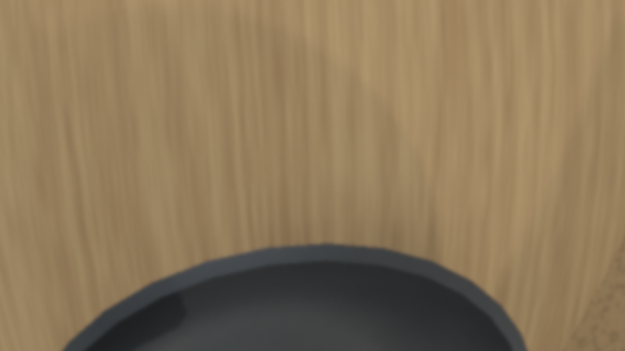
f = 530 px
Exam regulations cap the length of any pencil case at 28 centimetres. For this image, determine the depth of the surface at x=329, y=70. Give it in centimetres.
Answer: about 10 centimetres
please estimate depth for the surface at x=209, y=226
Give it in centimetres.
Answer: about 10.3 centimetres
